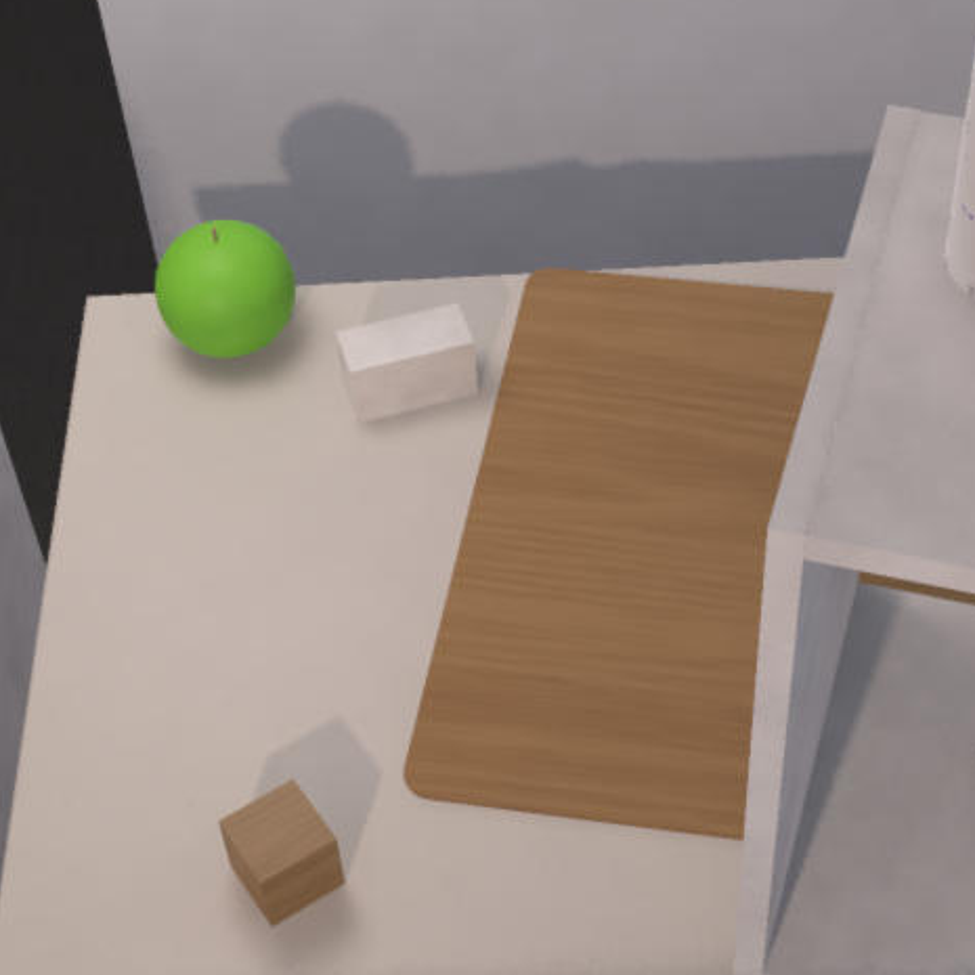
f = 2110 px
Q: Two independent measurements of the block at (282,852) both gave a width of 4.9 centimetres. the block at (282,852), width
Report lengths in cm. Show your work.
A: True span = 4.9 cm (as stated)
Answer: 4.9 cm
